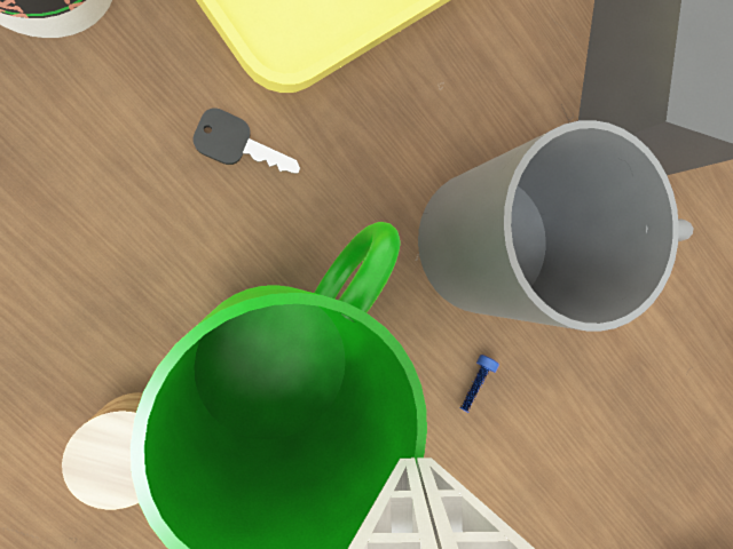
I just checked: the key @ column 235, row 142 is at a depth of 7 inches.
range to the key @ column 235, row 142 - 7 inches.
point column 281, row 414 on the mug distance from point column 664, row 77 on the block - 8 inches.
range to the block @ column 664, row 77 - 7 inches.
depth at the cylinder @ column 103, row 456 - 6 inches.
